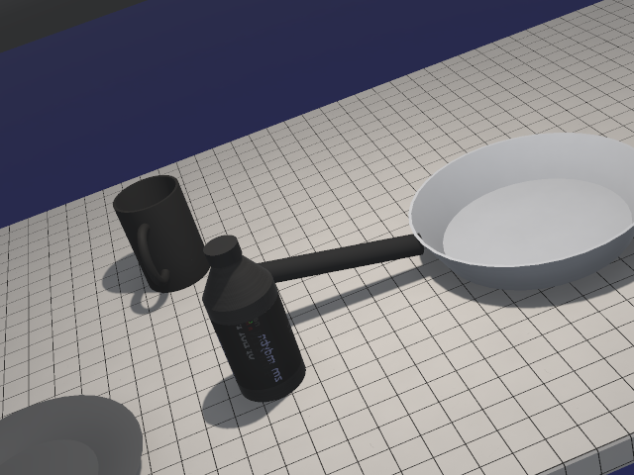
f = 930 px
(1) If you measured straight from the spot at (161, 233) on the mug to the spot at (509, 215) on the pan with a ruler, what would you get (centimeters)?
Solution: About 36.5 cm
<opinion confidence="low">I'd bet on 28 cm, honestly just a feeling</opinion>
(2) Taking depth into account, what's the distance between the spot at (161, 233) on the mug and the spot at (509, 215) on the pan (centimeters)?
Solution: About 36.5 cm
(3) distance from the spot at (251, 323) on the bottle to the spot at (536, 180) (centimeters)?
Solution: About 39.1 cm
